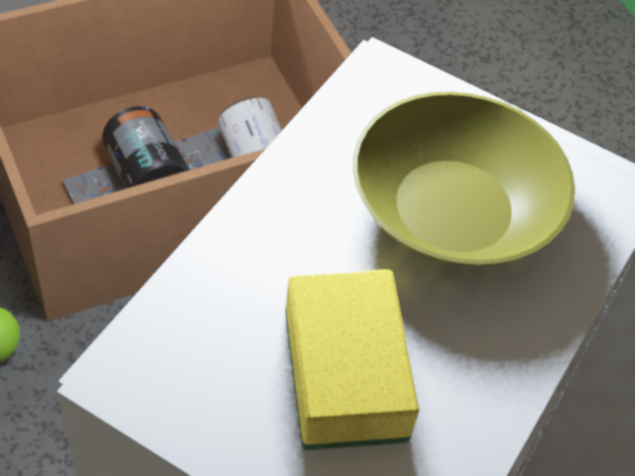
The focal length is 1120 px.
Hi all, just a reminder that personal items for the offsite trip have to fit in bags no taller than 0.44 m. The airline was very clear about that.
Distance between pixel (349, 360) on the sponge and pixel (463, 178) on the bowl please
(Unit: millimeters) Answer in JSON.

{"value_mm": 172}

